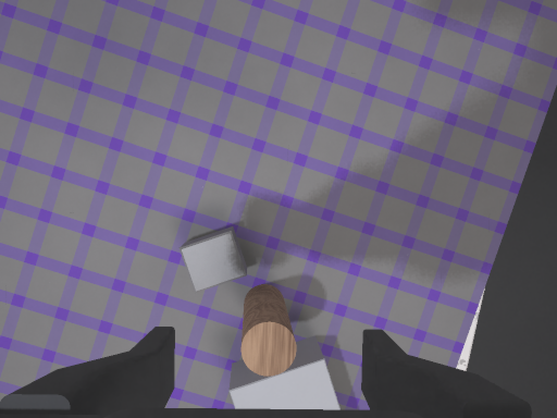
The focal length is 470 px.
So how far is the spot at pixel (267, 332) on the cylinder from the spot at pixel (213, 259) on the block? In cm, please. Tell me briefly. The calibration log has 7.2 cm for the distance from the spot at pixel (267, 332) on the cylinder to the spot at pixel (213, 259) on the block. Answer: Straight line: 7.2 cm.
